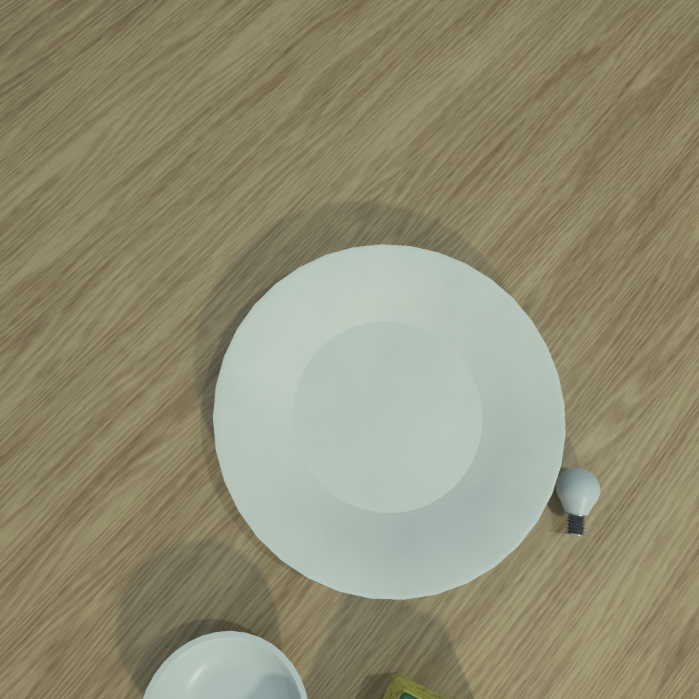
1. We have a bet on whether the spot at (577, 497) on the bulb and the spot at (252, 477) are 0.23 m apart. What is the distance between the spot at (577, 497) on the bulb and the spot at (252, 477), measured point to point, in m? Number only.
0.184
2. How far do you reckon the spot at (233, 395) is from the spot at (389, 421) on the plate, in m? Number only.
0.094
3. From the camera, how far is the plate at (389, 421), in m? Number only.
0.348
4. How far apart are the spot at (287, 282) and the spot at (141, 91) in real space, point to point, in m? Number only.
0.174
